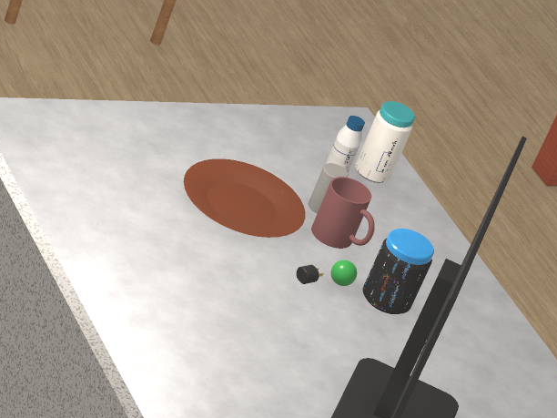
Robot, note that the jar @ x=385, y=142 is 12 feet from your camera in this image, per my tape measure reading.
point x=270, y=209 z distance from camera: 12 feet
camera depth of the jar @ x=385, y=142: 12 feet
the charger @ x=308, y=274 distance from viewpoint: 11 feet
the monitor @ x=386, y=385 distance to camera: 11 feet
